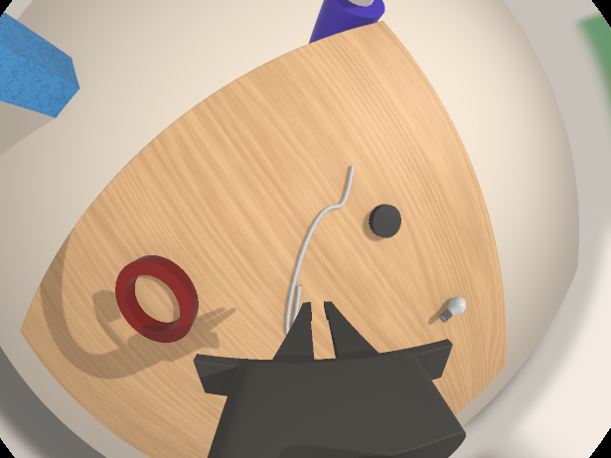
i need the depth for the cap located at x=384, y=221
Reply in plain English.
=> Measured from the camera, the cap located at x=384, y=221 is 263 mm away.
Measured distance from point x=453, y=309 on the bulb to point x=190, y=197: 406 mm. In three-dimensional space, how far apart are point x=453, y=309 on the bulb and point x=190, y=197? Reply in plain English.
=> Straight-line distance, point x=453, y=309 on the bulb to point x=190, y=197: 406 mm.
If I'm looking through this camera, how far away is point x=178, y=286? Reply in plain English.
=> The camera sees point x=178, y=286 at a depth of 220 mm.
